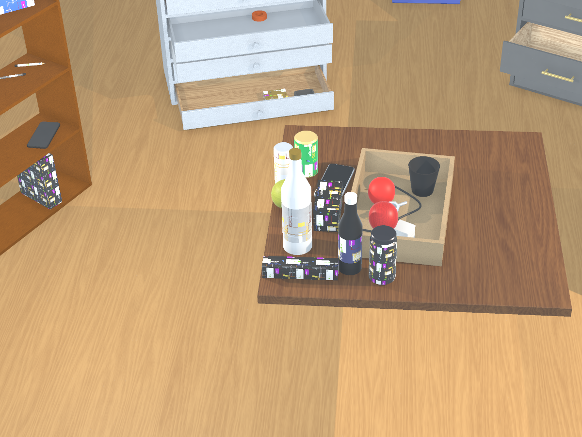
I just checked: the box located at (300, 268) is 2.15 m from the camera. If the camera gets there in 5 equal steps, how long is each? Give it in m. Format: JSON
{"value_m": 0.43}
